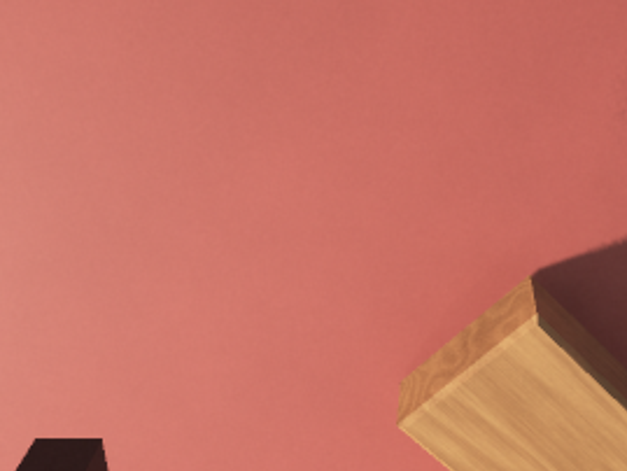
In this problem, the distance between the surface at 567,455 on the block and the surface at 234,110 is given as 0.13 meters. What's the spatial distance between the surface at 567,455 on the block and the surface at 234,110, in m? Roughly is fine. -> 0.13
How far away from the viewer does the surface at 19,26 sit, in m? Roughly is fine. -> 0.23
